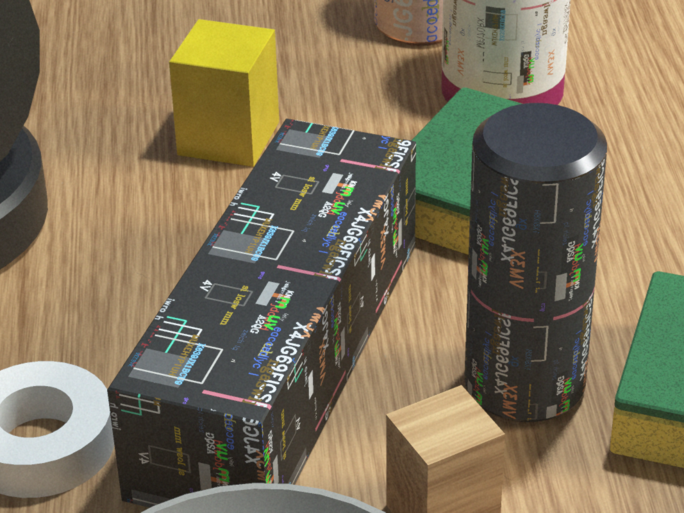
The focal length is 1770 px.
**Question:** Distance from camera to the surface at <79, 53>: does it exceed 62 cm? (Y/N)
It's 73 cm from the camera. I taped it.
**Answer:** Y

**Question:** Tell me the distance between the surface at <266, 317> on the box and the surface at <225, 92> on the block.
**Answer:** 15 cm

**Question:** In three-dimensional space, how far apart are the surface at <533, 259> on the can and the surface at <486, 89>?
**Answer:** 18 cm

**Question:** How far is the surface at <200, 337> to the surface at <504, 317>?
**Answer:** 9 cm

